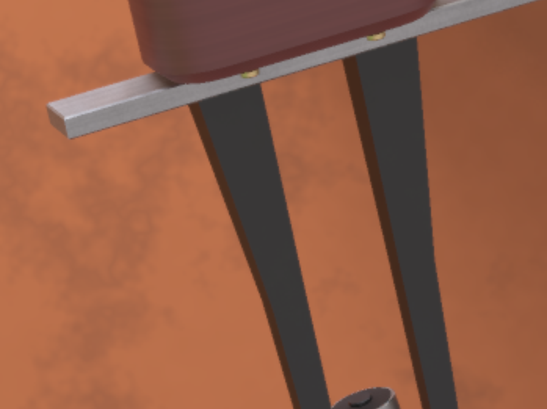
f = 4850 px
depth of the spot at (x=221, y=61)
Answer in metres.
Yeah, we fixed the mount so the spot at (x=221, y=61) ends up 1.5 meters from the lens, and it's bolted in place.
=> 1.5 meters
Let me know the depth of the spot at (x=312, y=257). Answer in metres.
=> 1.96 meters
